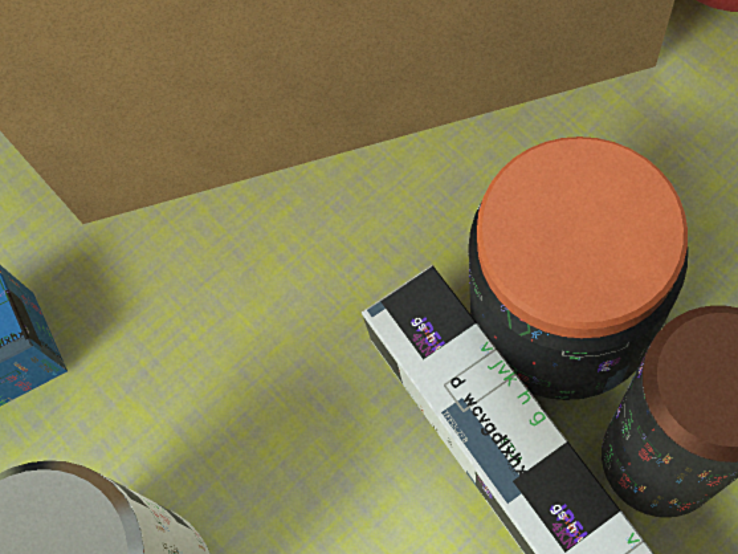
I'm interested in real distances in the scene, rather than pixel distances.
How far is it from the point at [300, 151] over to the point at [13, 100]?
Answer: 5.6 inches
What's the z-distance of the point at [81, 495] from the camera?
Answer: 14.3 inches
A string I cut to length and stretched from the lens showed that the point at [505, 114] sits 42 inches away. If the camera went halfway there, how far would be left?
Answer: 21 inches
